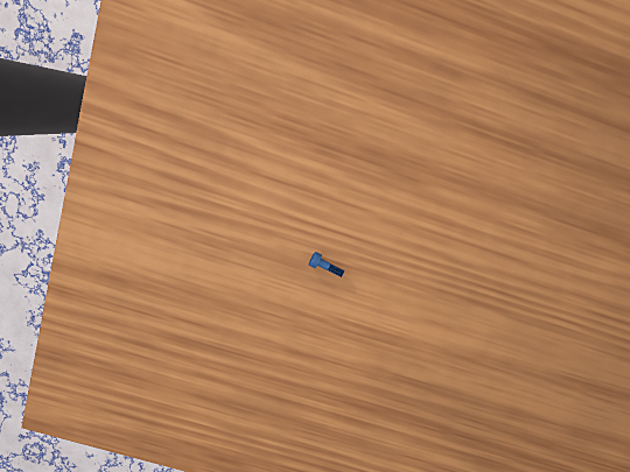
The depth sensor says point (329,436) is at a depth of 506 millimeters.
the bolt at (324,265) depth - 447 millimeters
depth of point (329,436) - 506 millimeters
